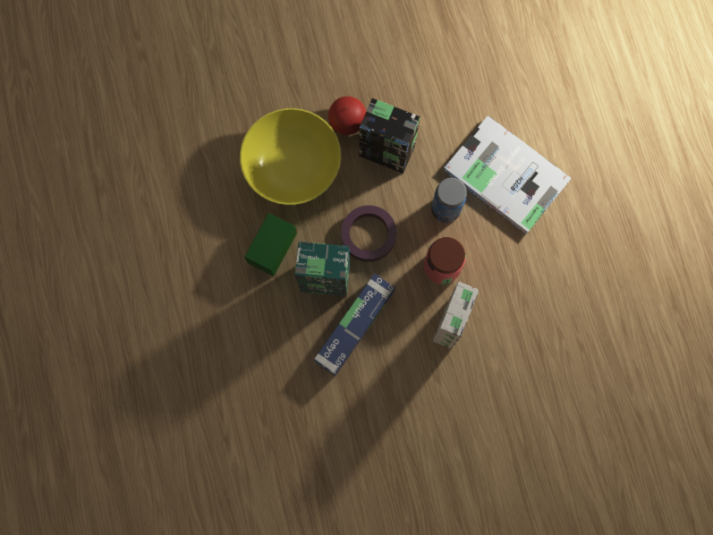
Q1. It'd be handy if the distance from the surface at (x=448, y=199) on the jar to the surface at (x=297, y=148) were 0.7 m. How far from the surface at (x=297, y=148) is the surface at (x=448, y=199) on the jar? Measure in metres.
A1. ~0.34 m

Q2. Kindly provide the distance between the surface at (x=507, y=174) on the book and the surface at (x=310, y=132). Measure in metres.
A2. ~0.4 m

